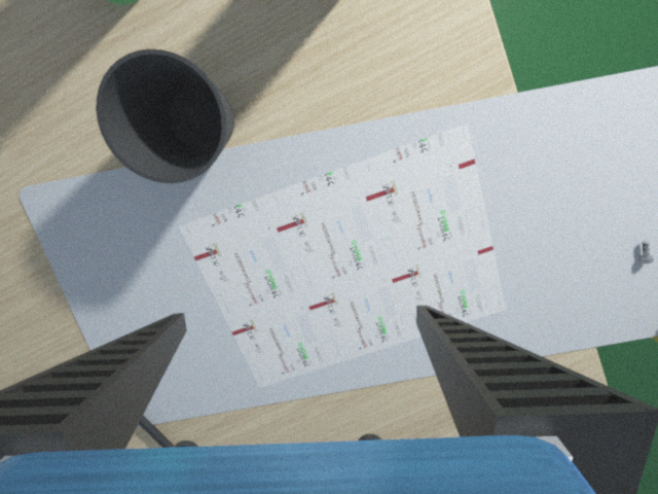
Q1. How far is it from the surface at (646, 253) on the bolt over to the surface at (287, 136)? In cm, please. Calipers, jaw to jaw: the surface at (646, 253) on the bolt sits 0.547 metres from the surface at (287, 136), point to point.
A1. I get 54.7 cm.

